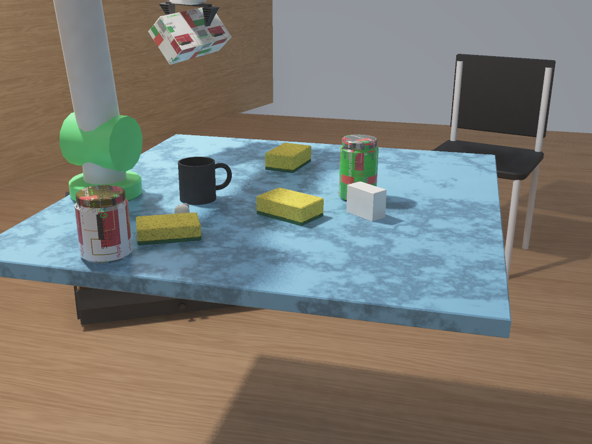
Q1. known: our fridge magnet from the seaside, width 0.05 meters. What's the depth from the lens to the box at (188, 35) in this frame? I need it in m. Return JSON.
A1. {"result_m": 1.586}

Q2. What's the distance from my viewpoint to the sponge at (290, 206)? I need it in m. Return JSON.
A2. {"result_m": 1.266}

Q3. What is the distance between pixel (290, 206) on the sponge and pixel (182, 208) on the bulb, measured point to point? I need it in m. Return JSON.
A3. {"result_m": 0.2}

